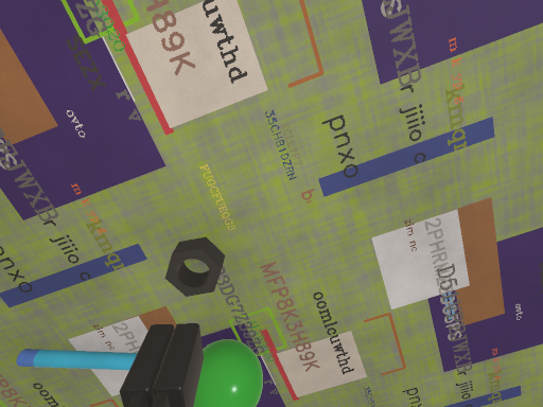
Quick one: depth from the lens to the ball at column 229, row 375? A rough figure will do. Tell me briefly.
Close to 18 cm.
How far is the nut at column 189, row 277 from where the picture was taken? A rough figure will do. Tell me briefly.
20 cm or so.
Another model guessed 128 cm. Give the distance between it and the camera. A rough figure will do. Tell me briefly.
20 cm.
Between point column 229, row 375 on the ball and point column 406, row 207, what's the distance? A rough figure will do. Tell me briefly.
Estimated: 16 cm.
